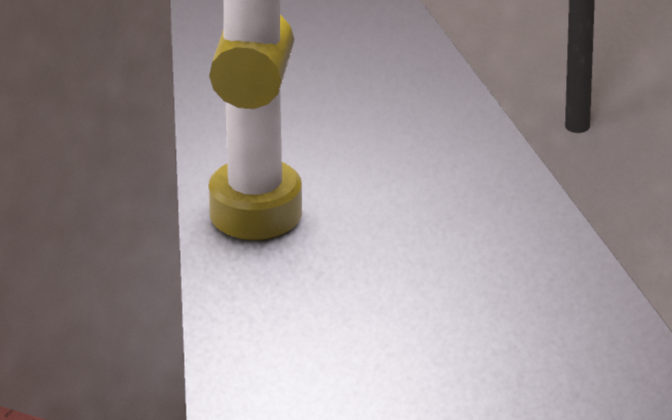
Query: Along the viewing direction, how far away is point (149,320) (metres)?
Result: The camera is 2.51 m from point (149,320).
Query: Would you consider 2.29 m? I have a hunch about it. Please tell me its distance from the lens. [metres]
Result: 2.51 m.
